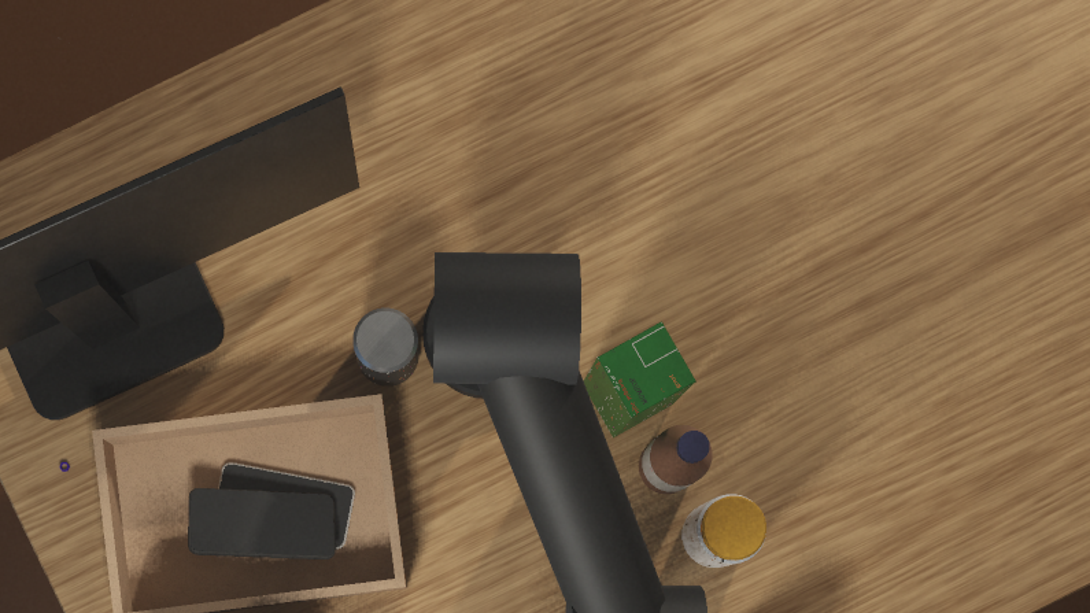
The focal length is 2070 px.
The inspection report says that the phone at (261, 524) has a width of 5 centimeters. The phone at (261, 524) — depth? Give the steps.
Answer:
True size = 5.0 cm, as given
Endpoints: (260, 556), (263, 491)
Size in pixels = √((263 − 260)² + (556 − 491)²) = 65 px
Depth = focal length × true size / size in pixels = 2070 × 5.0 / 65 = 159.2 cm
